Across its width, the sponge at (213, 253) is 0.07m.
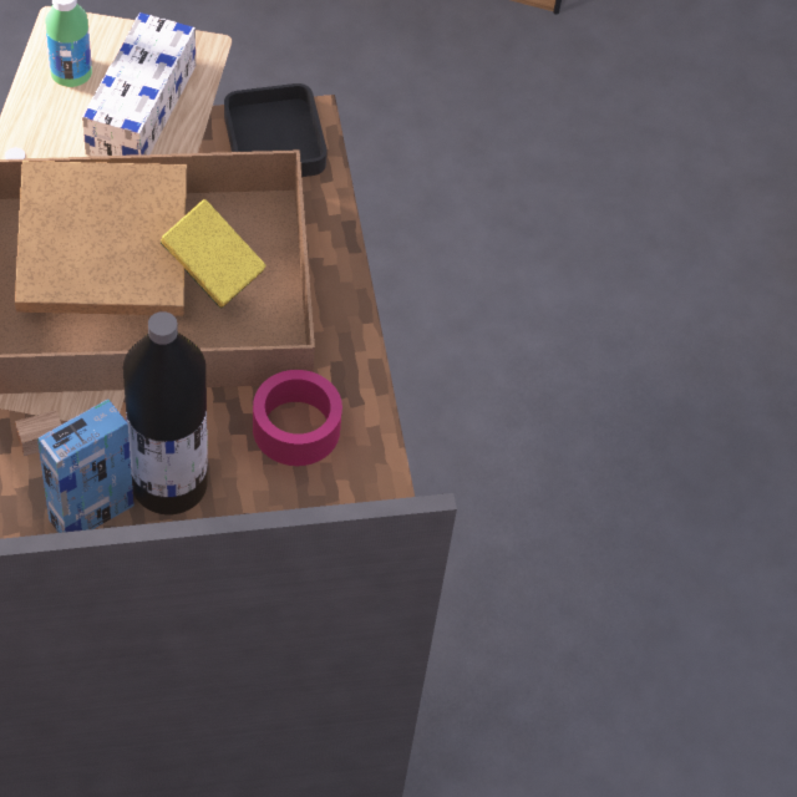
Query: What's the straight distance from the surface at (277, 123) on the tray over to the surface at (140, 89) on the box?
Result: 0.18m
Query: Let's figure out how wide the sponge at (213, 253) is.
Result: 0.07m
